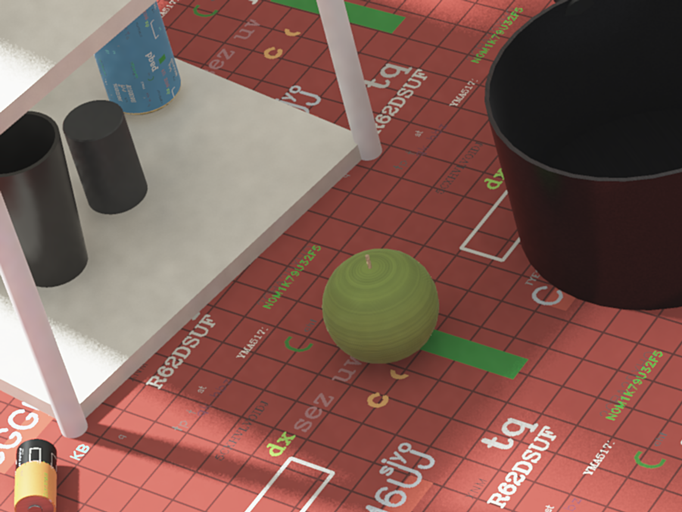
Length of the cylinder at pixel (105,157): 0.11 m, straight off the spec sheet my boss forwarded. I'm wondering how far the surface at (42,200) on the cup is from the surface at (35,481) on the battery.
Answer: 0.28 m
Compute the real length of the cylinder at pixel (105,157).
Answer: 0.11 m
